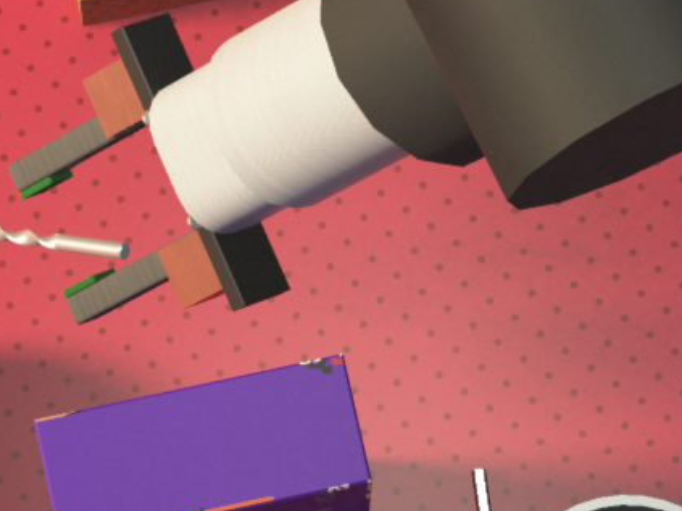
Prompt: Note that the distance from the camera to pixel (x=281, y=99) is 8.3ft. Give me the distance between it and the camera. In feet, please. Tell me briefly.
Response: No need to estimate: it's 8.3ft.

